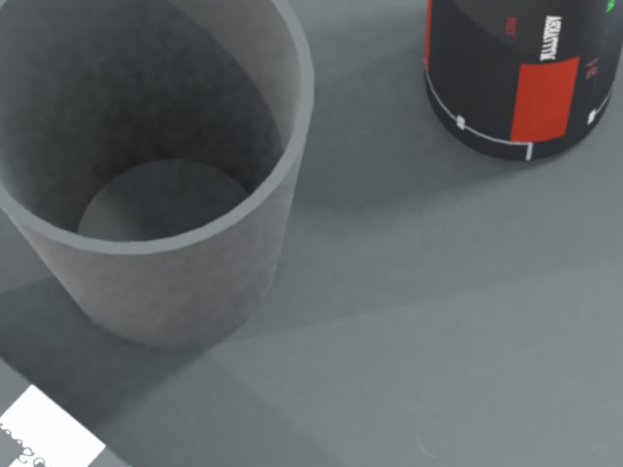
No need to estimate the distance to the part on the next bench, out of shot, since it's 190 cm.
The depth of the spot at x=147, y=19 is 57 cm.
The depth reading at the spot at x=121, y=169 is 63 cm.
